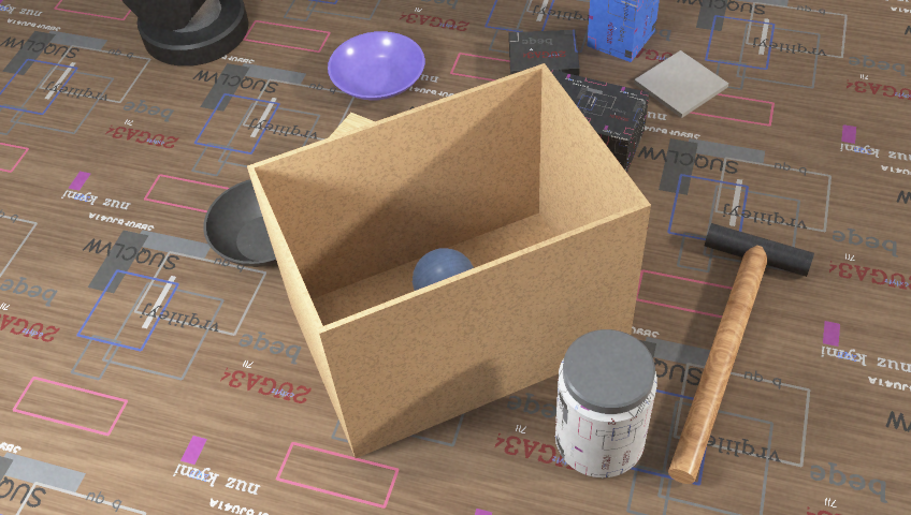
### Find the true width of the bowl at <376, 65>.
About 12.1 cm across.

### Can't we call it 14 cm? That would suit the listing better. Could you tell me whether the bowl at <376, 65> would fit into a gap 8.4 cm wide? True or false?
false

